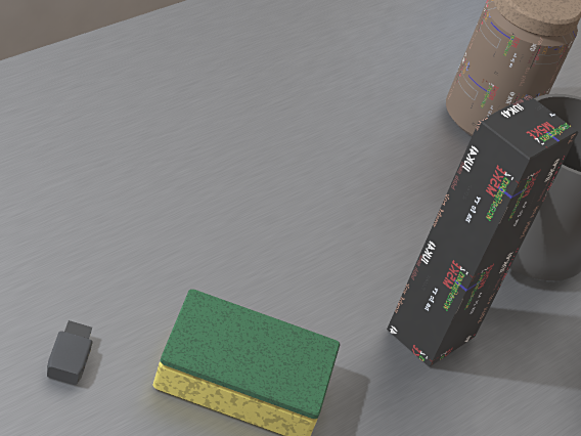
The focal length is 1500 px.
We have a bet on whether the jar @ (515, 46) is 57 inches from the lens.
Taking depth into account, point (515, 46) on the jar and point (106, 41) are 12.1 inches apart.
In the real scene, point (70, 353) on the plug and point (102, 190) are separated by 6.4 inches, point to point.
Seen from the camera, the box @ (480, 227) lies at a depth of 35.5 inches.
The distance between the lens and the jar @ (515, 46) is 43.5 inches.
